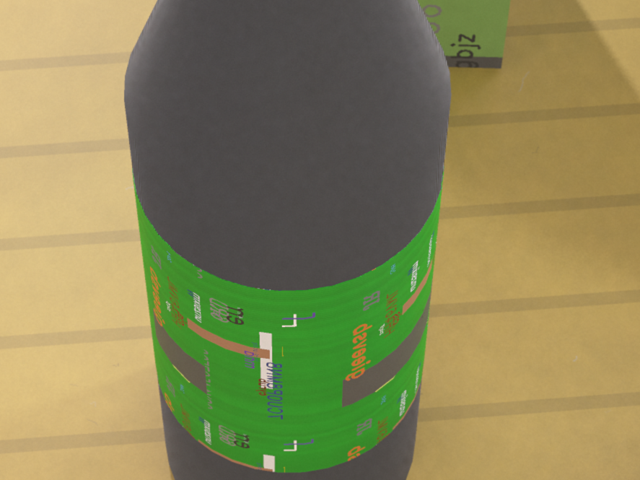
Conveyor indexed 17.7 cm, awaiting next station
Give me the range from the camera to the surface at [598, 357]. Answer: 50.1 cm
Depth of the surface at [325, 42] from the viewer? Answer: 33.6 cm
